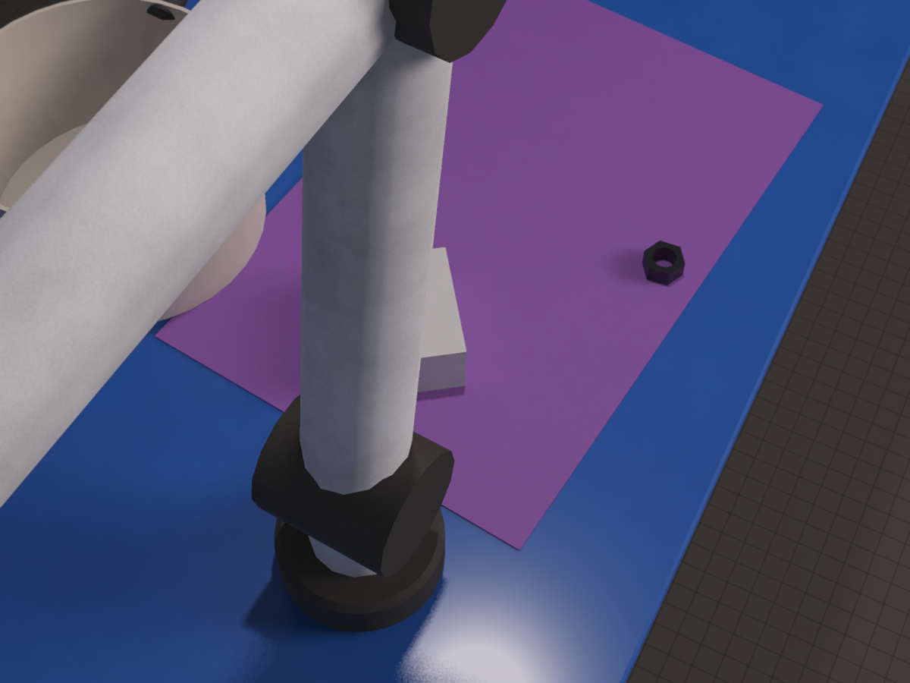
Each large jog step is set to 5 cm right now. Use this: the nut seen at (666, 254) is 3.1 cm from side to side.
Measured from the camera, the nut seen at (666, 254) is 104.3 cm away.
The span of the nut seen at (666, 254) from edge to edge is 3.1 cm.
